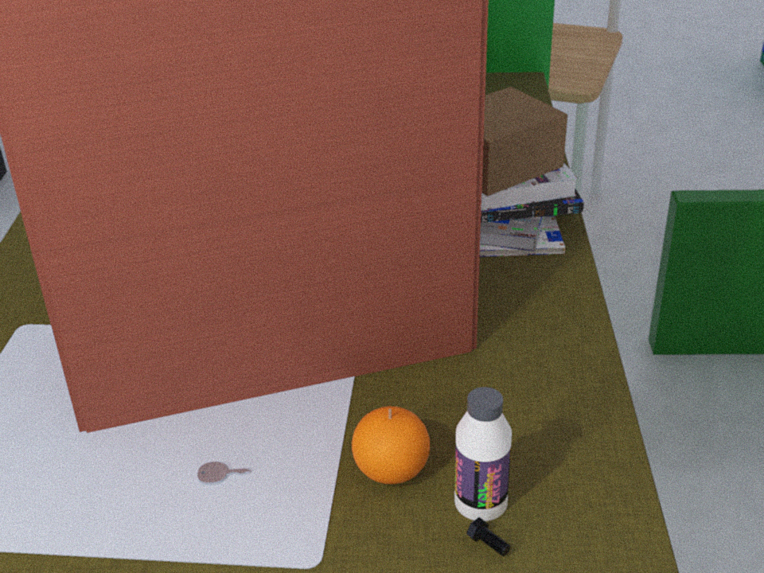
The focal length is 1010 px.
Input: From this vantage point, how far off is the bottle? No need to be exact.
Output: About 86 centimeters.
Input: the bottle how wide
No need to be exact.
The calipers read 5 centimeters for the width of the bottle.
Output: 5 centimeters.
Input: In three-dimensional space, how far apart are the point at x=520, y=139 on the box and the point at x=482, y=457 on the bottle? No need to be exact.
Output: About 55 centimeters.
